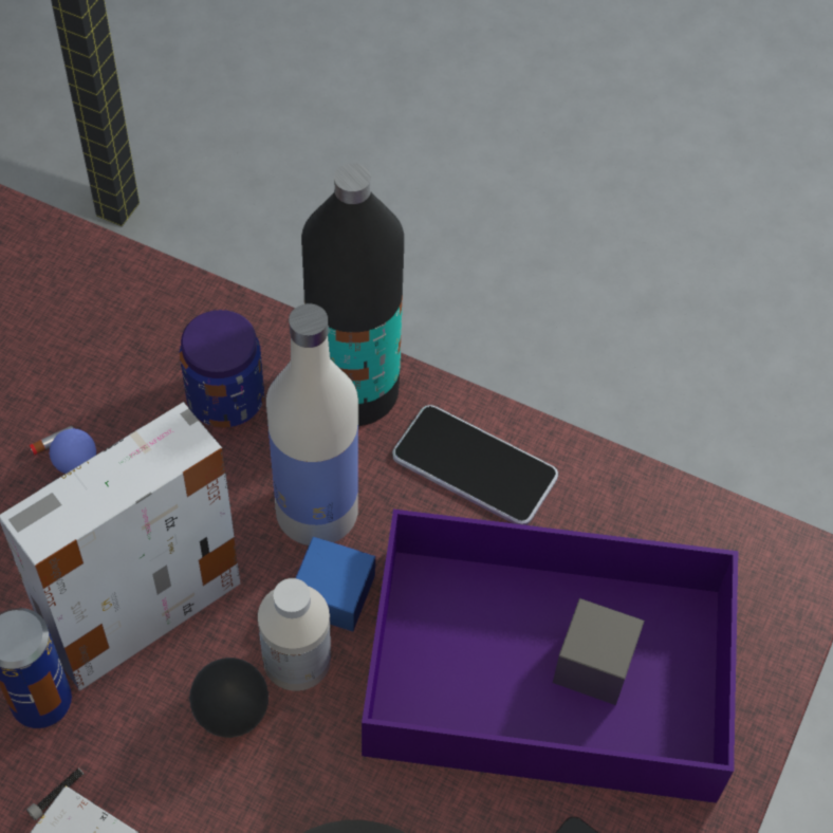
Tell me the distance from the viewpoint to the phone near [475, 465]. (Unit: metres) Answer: about 1.55 metres
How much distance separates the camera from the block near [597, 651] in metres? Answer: about 1.4 metres
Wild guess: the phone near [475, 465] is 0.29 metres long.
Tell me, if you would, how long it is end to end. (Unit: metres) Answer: about 0.14 metres
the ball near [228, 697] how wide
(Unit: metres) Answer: about 0.06 metres
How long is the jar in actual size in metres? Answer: about 0.11 metres
